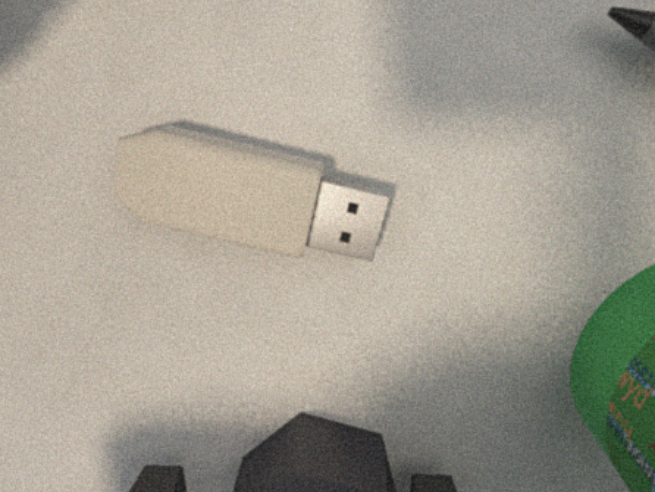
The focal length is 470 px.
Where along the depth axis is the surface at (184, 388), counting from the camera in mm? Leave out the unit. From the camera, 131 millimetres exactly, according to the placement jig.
131
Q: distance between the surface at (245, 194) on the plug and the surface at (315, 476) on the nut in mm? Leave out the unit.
68
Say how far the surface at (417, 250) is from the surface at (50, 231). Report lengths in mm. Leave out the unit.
90
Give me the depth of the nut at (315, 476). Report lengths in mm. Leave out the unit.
111
